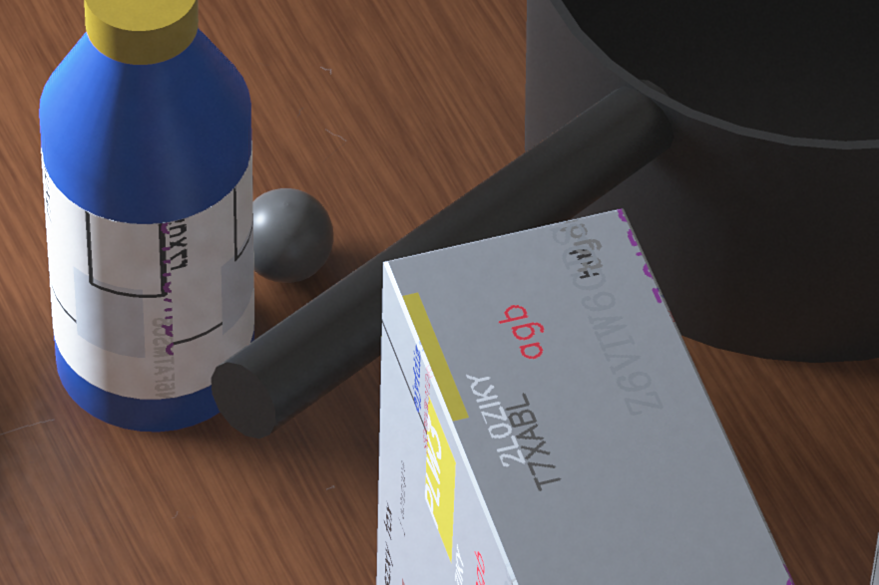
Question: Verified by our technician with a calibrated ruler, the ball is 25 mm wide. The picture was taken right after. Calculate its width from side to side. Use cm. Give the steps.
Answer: Physical size ≈ 2.5 cm (your figure)
There's nothing to calculate: the width is 2.5 cm.
